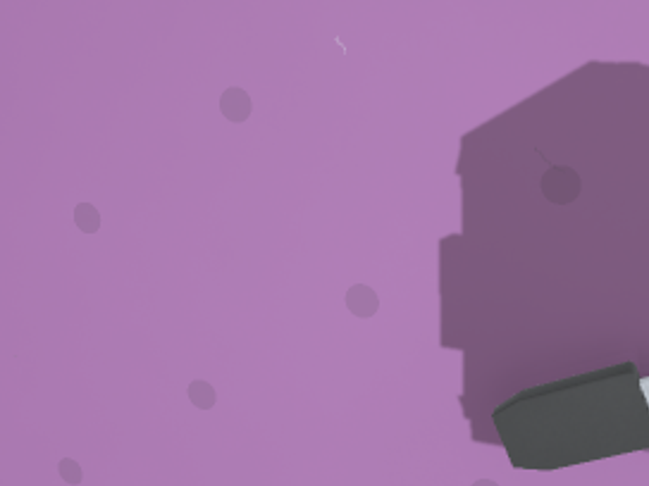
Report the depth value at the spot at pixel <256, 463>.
I'd say 162 millimetres.
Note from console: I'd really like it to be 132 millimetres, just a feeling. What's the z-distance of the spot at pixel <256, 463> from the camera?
Roughly 162 millimetres.
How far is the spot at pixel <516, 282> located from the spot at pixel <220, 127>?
I'd say 62 millimetres.
